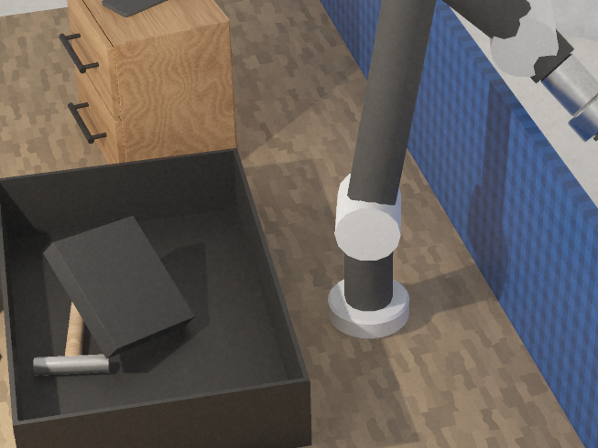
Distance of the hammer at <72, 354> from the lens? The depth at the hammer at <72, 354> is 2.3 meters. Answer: The z-distance from the camera to the hammer at <72, 354> is 2.3 meters.
